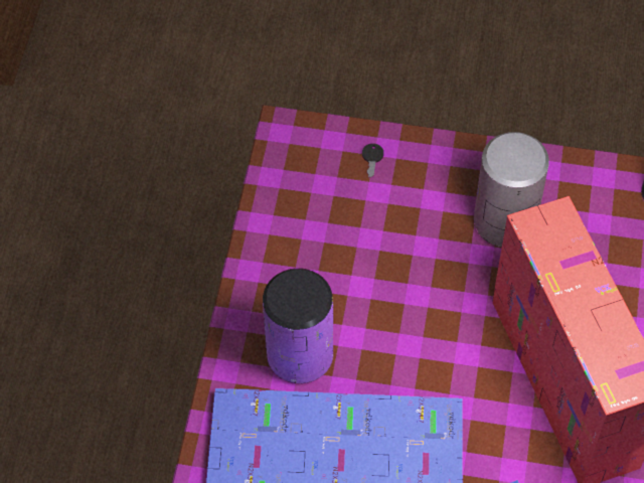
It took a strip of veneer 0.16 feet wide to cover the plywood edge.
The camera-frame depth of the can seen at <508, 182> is 5.1 feet.
